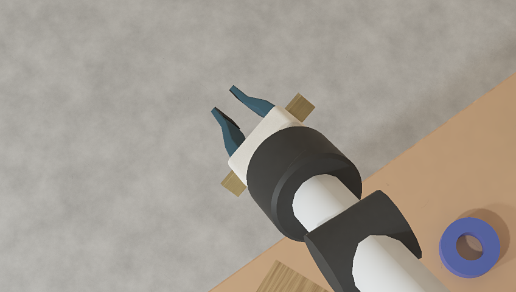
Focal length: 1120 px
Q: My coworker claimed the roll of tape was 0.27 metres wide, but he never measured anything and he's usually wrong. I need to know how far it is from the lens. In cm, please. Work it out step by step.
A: True size ≈ 6.4 cm
Edges: (444, 231), (494, 264)
Apparent size = sqrt((494 - 444)^2 + (264 - 231)^2) = 60 px
Distance = focal length * true size / apparent size = 1120 * 6.4 / 60 = 119.5 cm
